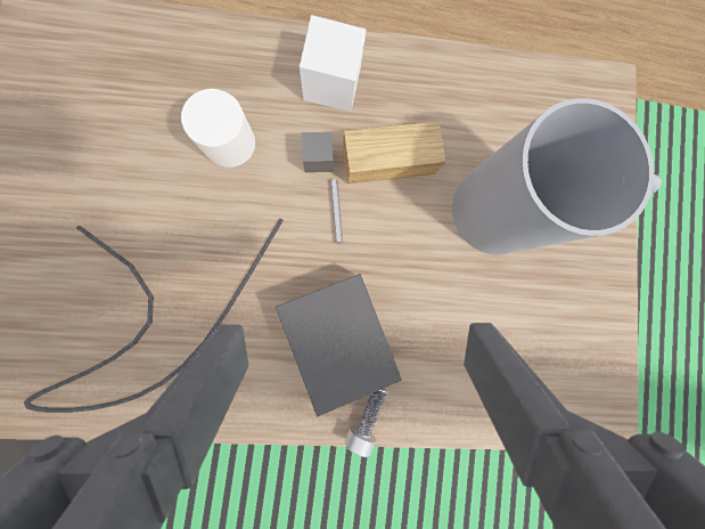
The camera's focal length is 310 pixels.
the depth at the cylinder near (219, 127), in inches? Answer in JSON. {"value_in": 8.9}
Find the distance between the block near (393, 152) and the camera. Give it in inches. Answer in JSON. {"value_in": 9.7}
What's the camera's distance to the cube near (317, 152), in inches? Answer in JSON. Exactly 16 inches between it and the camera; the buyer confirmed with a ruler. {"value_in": 16}
